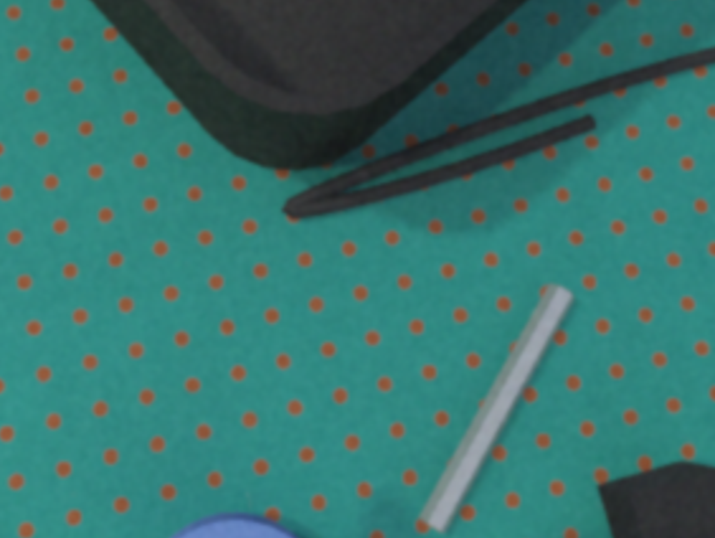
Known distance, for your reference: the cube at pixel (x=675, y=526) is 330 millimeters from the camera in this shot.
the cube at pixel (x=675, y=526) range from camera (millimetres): 330
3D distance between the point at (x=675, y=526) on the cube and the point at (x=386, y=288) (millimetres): 108
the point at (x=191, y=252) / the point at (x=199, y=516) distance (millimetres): 81
